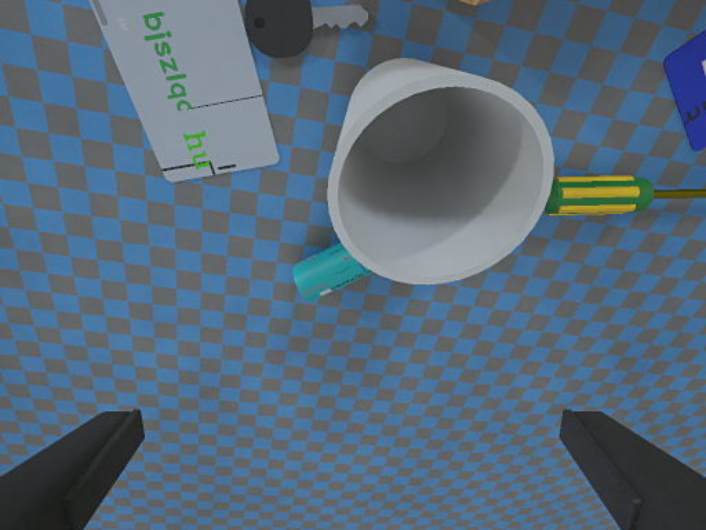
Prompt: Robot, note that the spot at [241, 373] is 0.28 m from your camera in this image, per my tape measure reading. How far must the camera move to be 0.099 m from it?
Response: 0.181 m

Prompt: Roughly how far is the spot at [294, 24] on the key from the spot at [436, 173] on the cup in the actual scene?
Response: Approximately 0.08 m

